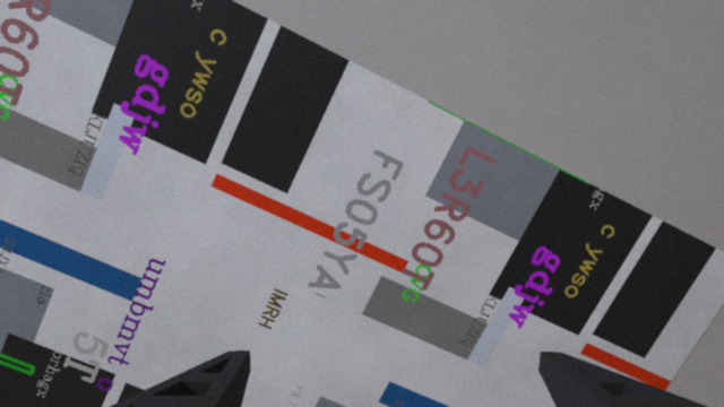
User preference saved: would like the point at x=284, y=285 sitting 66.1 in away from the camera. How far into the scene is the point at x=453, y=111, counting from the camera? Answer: I'd say 5.4 in.
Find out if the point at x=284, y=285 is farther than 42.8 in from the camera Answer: no
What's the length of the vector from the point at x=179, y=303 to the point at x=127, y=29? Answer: Just about 3.1 in.
